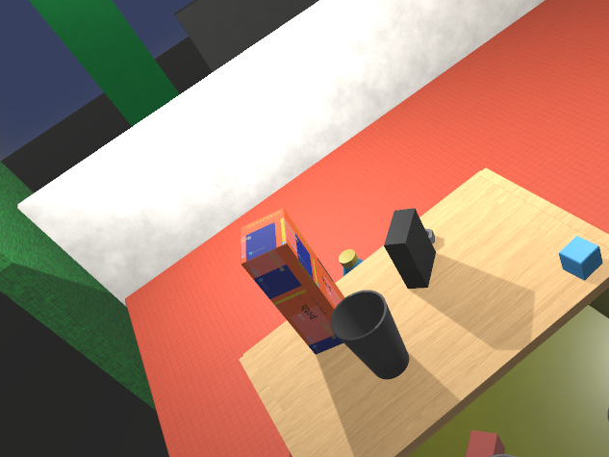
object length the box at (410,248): 0.108 meters
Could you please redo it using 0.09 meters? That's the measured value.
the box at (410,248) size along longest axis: 0.09 meters
